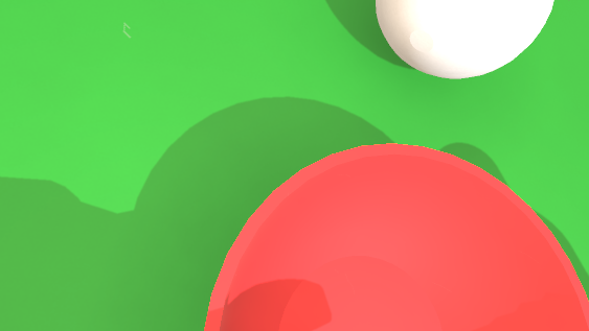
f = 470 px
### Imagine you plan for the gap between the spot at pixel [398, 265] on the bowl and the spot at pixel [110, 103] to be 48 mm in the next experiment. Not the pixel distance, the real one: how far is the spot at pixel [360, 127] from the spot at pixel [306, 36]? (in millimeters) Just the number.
39

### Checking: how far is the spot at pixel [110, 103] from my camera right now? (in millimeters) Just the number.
142

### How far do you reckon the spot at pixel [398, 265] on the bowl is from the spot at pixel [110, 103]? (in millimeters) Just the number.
102

